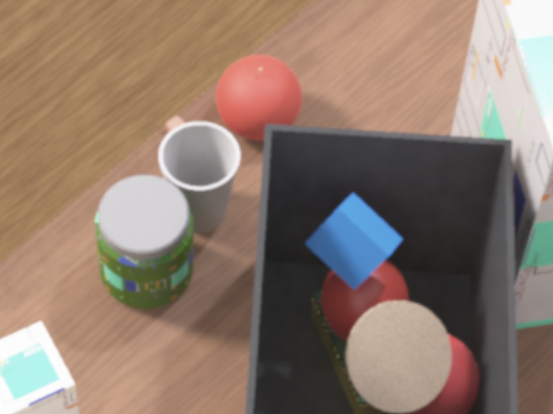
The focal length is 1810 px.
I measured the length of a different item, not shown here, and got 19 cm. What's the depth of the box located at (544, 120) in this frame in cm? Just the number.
140

